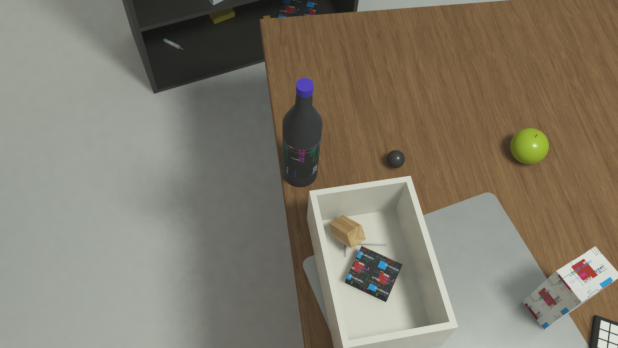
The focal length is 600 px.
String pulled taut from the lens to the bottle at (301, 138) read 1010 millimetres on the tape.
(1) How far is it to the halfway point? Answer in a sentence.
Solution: That comes to 505 millimetres.
